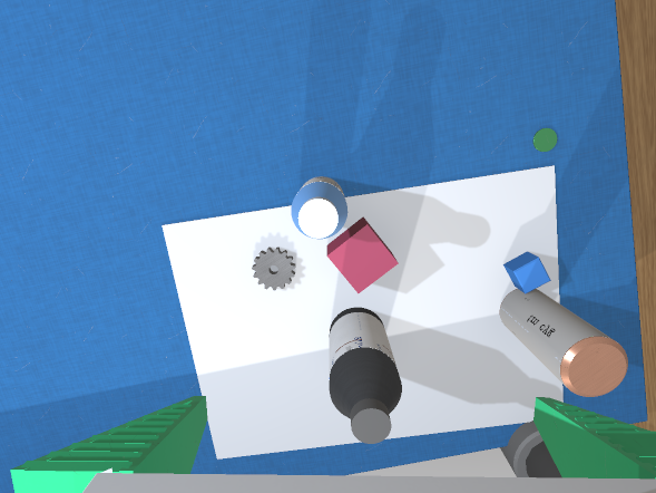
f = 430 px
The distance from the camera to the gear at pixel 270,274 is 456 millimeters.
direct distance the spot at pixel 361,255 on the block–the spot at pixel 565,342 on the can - 185 millimeters.
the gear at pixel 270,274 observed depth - 456 millimeters.
